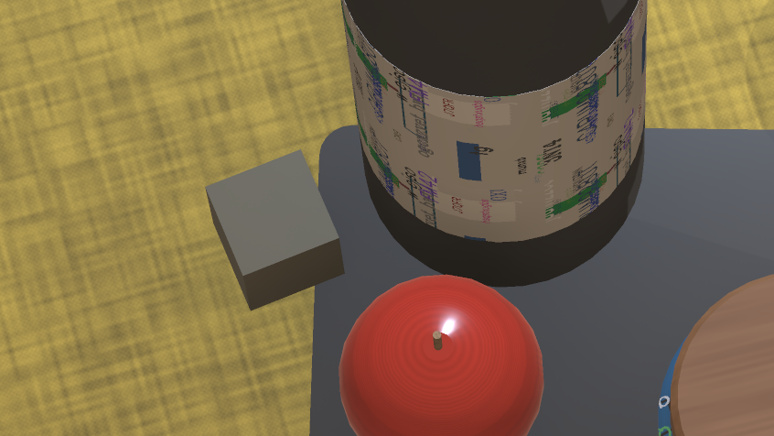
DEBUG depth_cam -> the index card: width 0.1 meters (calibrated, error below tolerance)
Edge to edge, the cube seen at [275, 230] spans 0.03 meters.
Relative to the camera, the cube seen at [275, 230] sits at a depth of 1.43 meters.
